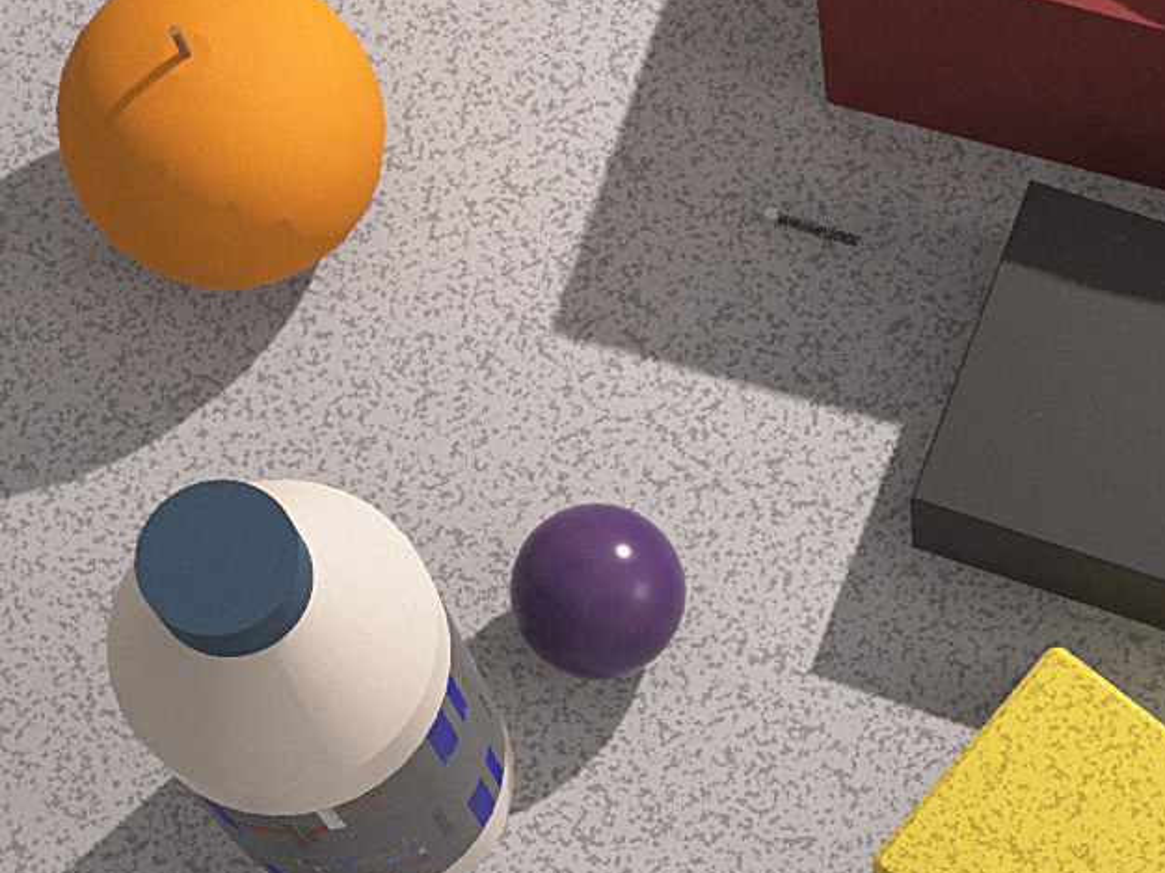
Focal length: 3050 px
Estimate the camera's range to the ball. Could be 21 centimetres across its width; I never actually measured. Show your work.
Real size ≈ 3.9 cm
Edge pixels: (535, 529), (660, 654)
Size in the image = √((660 − 535)² + (654 − 529)²) = 177 px
Distance from the camera = focal length × real size ÷ size in the image = 3050 × 3.9 ÷ 177 = 67.2 cm
